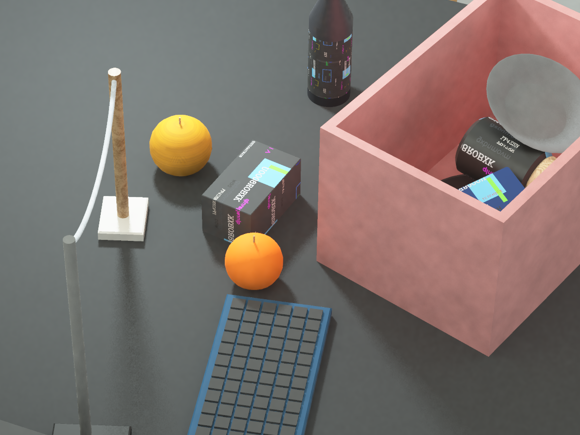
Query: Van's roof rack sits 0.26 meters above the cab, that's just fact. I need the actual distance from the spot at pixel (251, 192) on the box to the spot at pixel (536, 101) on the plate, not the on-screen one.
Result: 0.37 meters
